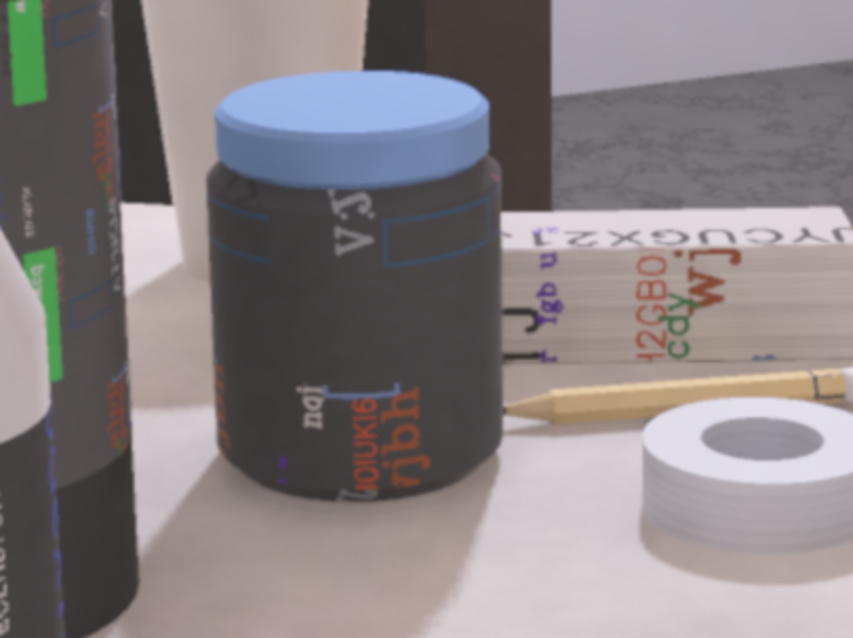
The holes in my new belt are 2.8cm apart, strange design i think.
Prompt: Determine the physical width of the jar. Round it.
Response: Somewhere near 8cm.

